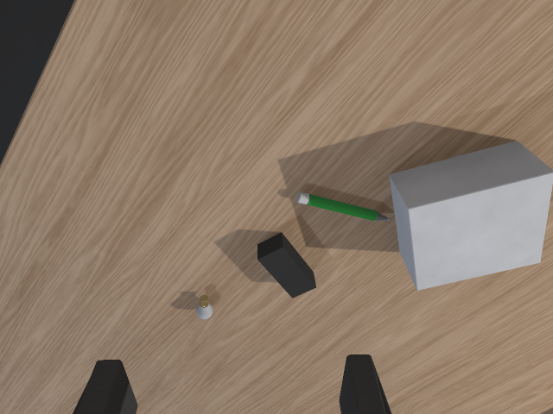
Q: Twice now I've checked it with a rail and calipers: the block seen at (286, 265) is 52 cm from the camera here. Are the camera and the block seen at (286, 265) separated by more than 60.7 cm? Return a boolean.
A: false
